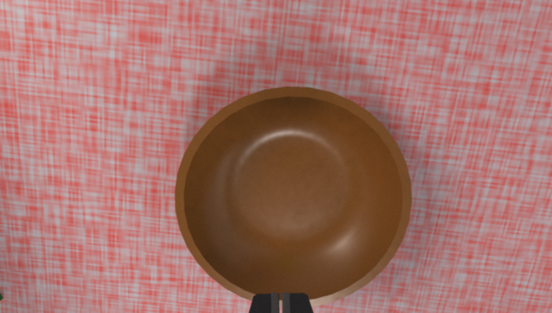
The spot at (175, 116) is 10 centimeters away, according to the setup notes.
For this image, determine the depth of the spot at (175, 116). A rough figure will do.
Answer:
The z-distance from the camera to the spot at (175, 116) is 10 centimeters.
